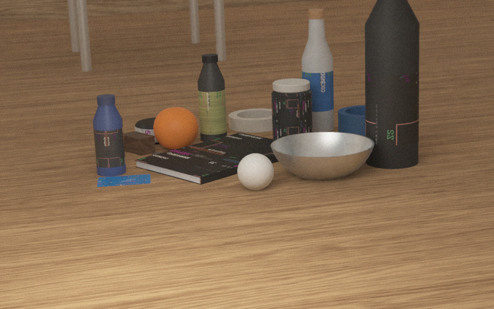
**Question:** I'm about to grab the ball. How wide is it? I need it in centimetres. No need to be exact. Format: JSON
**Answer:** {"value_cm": 6}

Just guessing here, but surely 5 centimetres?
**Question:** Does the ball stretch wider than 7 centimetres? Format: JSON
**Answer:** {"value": false}

